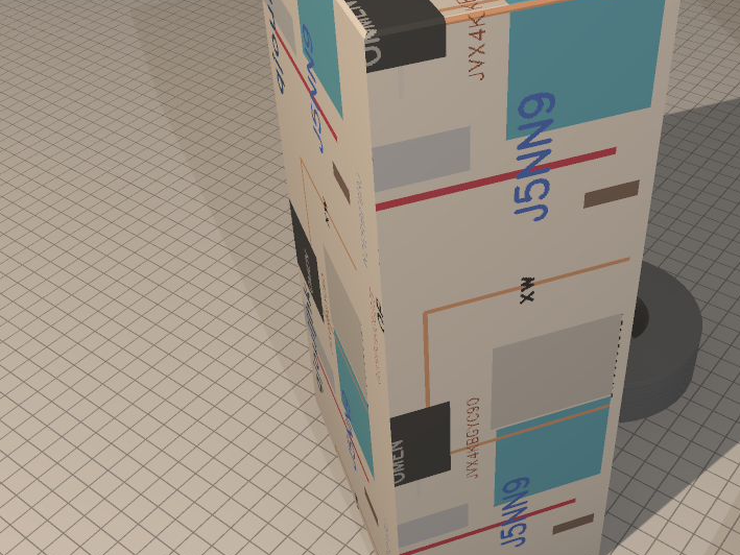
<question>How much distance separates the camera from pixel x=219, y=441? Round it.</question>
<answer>~34 cm</answer>
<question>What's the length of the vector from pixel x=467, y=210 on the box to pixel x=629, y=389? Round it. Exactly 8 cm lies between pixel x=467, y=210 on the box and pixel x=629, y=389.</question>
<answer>8 cm</answer>
